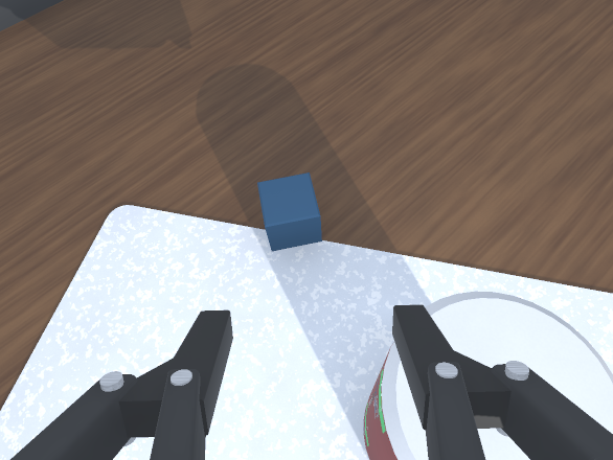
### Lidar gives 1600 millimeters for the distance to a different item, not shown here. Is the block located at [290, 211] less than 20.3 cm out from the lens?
nope

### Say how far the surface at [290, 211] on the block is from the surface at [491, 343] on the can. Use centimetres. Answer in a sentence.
That's roughly 14.6 cm.

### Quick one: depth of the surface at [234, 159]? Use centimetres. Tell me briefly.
32.7 cm or so.

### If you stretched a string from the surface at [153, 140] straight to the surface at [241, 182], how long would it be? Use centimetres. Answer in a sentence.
They're about 8.8 cm apart.

